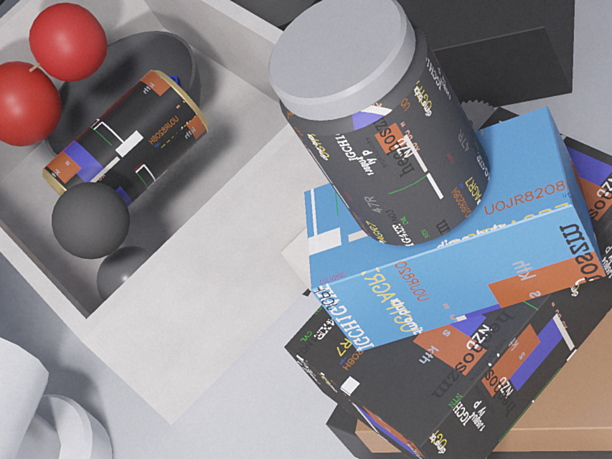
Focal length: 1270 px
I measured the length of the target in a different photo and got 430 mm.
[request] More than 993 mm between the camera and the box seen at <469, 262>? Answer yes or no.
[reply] No
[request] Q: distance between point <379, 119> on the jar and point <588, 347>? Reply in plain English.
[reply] Roughly 217 mm in a straight line.
